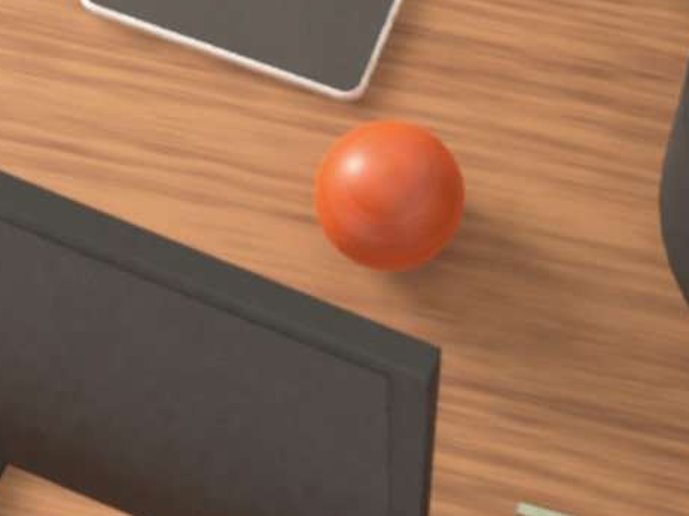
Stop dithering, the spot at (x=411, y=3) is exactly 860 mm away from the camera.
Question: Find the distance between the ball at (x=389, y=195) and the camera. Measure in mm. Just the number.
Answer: 778

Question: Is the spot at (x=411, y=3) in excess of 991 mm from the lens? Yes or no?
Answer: no

